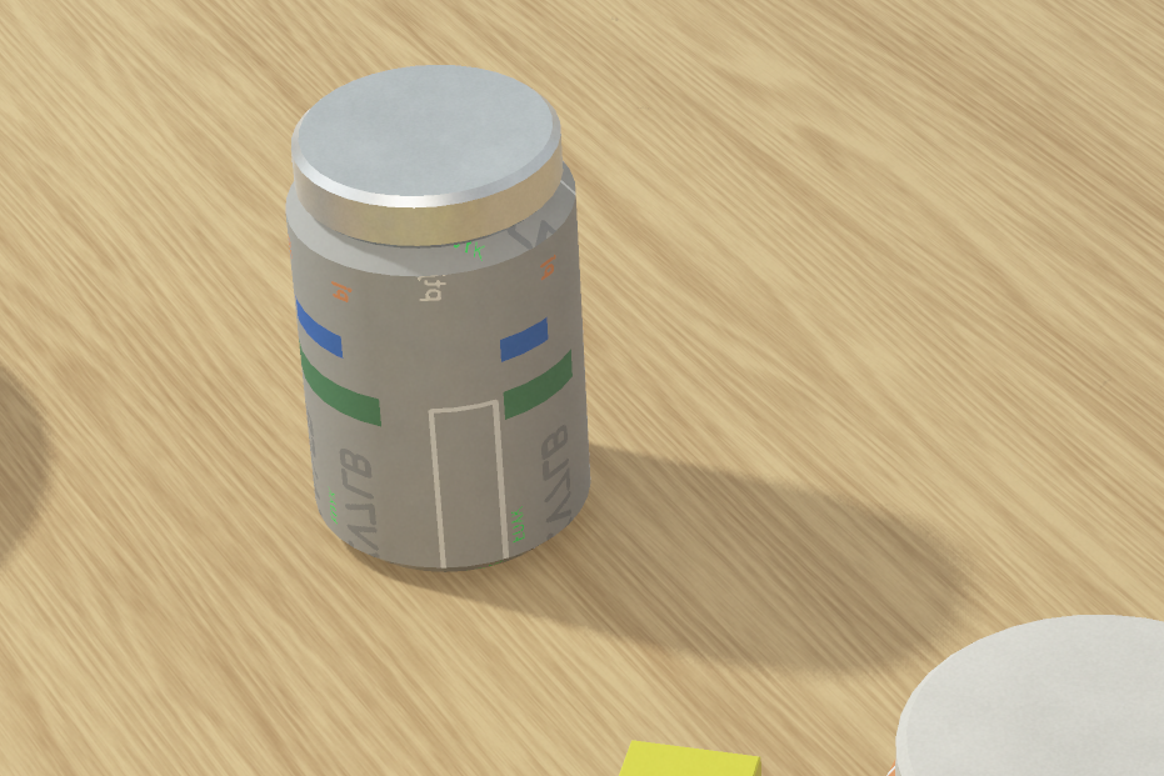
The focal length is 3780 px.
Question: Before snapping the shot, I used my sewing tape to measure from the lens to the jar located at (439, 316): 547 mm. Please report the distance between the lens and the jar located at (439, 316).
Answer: It's 547 mm away.

